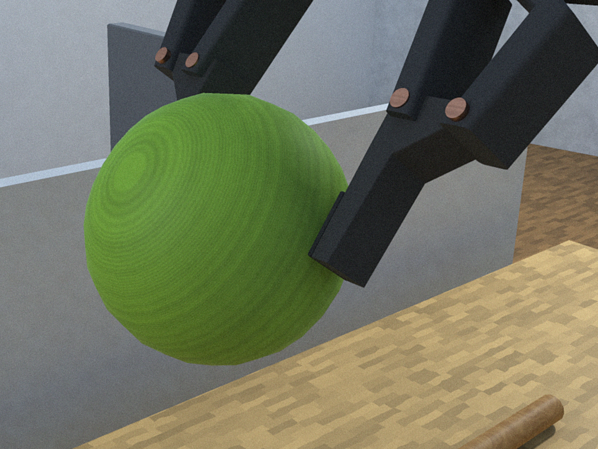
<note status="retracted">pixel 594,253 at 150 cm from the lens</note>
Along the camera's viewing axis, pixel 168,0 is 333.2 cm out.
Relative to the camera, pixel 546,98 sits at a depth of 18.6 cm.
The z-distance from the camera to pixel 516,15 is 414.9 cm.
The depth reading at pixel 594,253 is 121.5 cm.
